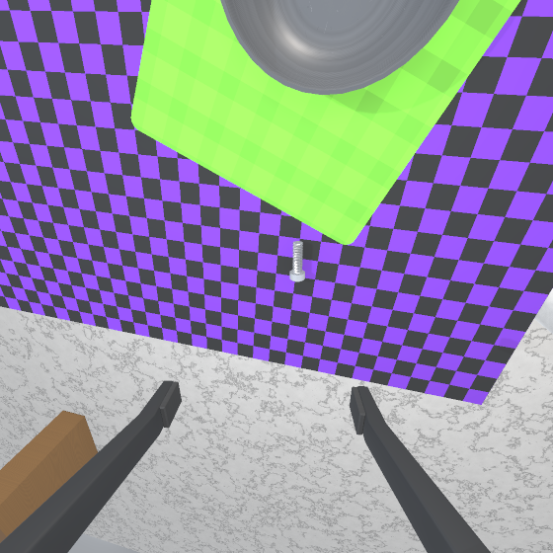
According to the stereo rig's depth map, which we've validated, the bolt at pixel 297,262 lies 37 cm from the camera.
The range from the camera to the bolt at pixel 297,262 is 37 cm.
